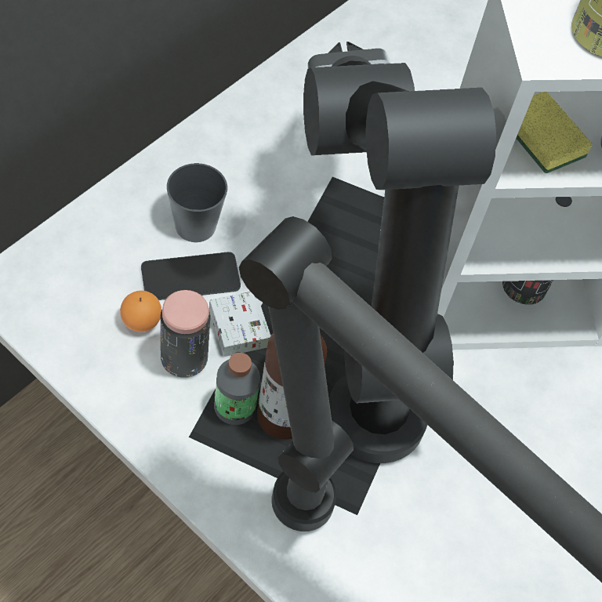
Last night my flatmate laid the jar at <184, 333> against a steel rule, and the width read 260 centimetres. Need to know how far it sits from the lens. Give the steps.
260 centimetres can't be right, so I'll go by the picture.
Real size ≈ 6.5 cm
Edge pixels: (161, 333), (208, 333)
Apparent size = 208 - 161 = 47 px
Focal length ≈ 1120 px
Depth = focal length · real size / apparent size = 1120 · 6.5 / 47 = 154.9 cm
